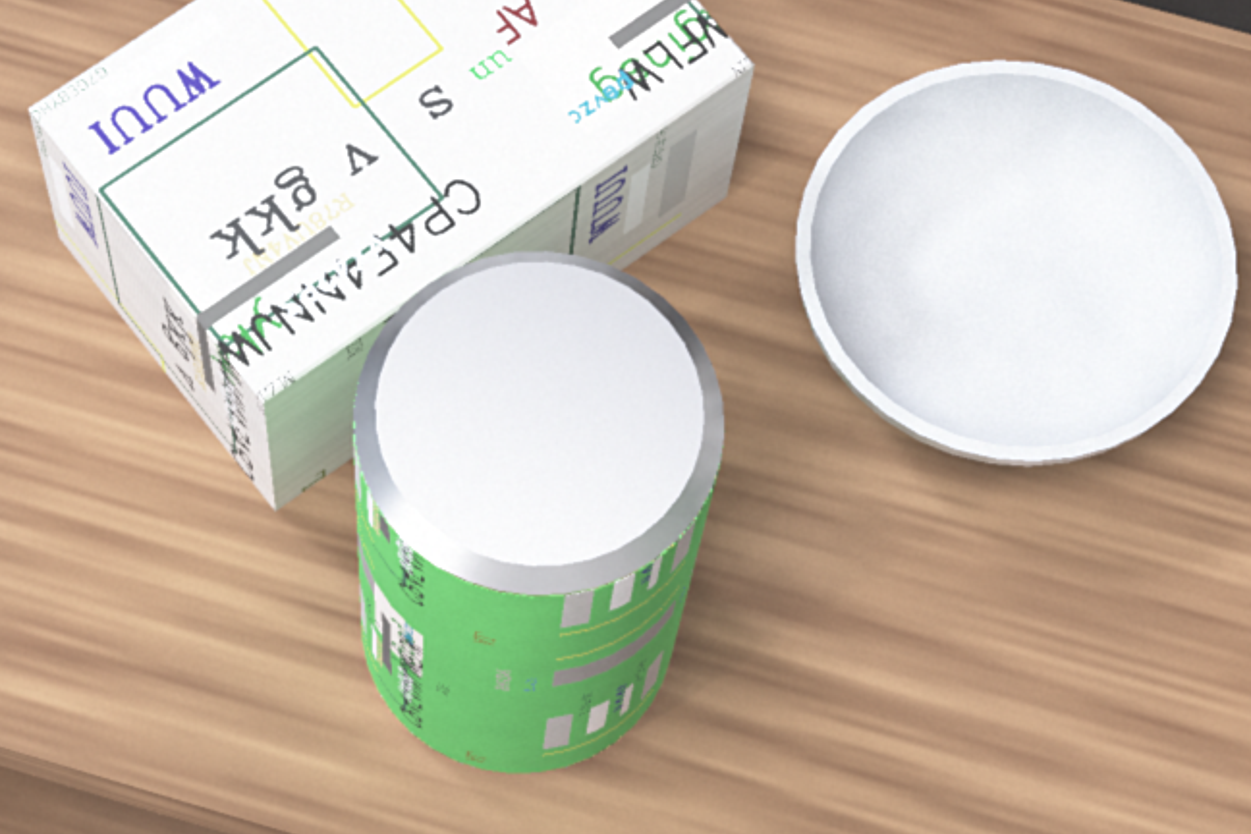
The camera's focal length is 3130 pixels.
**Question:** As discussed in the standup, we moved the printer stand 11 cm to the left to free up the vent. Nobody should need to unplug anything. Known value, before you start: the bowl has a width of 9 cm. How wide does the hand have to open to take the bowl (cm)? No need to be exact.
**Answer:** 9 cm

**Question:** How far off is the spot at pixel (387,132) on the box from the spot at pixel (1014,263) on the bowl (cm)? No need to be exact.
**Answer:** approximately 15 cm

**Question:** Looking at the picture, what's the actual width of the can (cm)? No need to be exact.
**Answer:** approximately 6 cm

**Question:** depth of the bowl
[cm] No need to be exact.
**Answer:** approximately 67 cm

